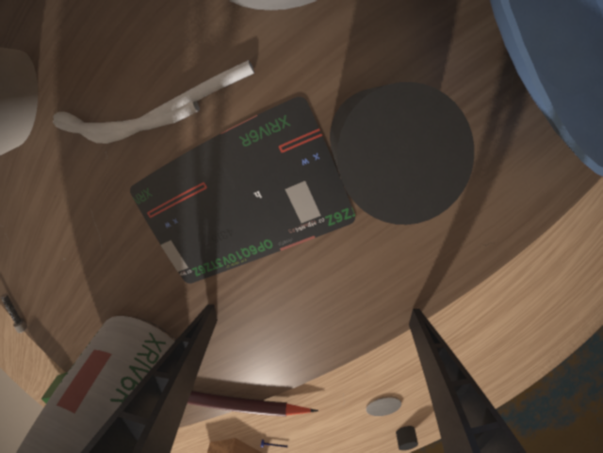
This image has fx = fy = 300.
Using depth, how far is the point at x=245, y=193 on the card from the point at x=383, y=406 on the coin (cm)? From the point at x=245, y=193 on the card to the point at x=383, y=406 on the coin it is 16.8 cm.
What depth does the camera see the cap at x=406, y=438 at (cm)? The cap at x=406, y=438 is at a depth of 18 cm.
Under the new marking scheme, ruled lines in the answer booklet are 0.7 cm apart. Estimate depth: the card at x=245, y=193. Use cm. The depth of the card at x=245, y=193 is 11.6 cm.
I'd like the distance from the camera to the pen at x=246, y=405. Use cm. The distance between the lens and the pen at x=246, y=405 is 16.6 cm.
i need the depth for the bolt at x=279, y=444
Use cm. The camera sees the bolt at x=279, y=444 at a depth of 20.2 cm.
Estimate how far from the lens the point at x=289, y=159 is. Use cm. The point at x=289, y=159 has a depth from the camera of 11 cm.
